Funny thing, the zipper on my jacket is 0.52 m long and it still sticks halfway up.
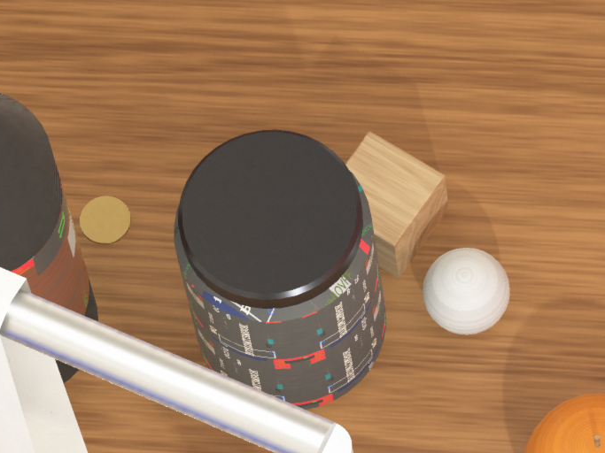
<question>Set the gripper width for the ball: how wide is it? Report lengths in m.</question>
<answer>approx. 0.04 m</answer>
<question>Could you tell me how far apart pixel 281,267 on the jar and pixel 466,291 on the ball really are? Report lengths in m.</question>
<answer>approx. 0.13 m</answer>
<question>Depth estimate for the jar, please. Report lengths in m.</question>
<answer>approx. 2.33 m</answer>
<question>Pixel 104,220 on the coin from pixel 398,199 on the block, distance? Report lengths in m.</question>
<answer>approx. 0.14 m</answer>
